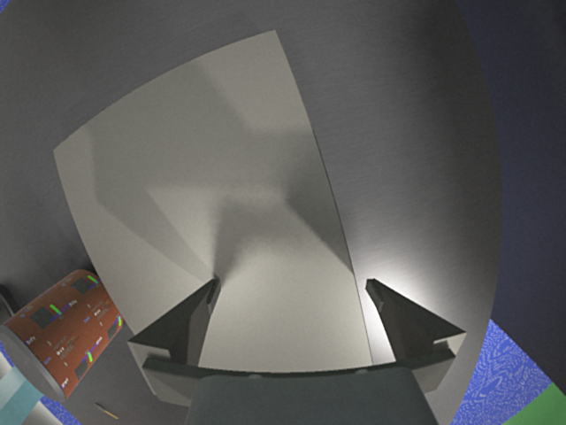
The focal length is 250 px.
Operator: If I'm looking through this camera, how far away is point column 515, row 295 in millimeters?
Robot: About 372 mm
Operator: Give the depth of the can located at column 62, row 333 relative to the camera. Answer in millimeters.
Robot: About 109 mm
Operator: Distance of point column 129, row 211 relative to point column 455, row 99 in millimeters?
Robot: About 246 mm
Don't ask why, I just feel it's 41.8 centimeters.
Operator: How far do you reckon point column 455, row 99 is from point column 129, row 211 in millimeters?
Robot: About 246 mm
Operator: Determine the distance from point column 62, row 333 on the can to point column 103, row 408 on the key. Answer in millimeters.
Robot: About 325 mm
